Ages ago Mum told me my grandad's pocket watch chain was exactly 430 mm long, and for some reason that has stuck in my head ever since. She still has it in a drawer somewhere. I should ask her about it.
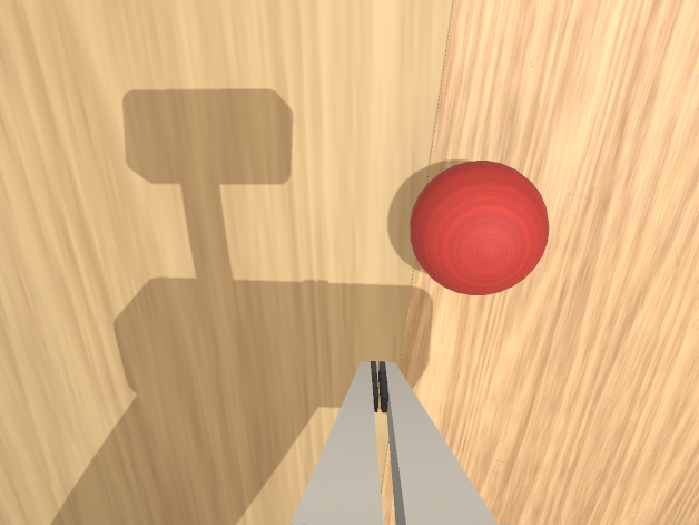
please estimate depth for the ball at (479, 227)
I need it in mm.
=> 171 mm
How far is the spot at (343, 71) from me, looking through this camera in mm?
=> 208 mm
